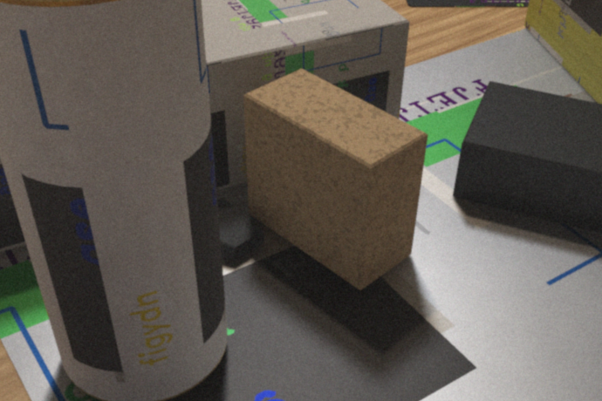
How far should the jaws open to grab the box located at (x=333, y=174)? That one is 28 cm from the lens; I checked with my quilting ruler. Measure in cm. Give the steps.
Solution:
Depth = 28.0 cm (as stated)
Edge pixels: (245, 135), (414, 222)
Span in the image = √((414 − 245)² + (222 − 135)²) = 190 px
Focal length ≈ 770 px
Physical span = depth × span in the image / focal length = 28.0 × 190 / 770 = 6.9 cm
